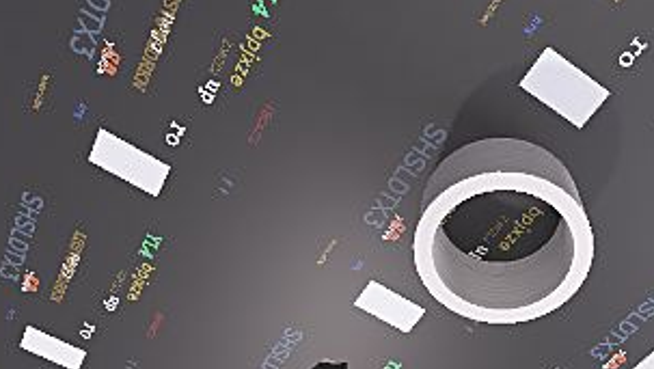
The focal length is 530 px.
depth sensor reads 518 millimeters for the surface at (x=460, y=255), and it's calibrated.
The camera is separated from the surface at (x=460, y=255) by 518 millimeters.
